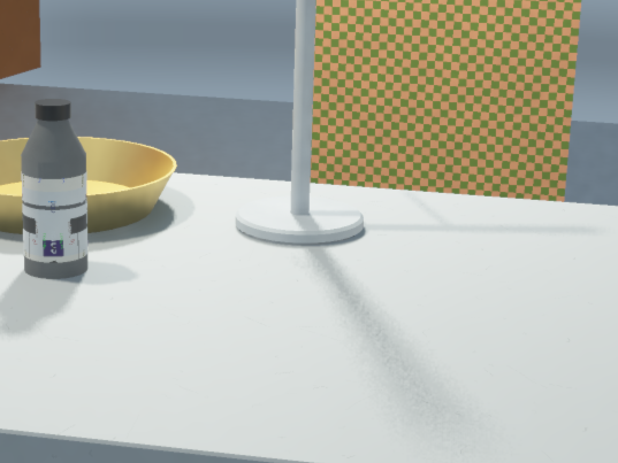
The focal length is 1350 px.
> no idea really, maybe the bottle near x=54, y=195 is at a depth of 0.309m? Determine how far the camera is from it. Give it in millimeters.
1135 mm
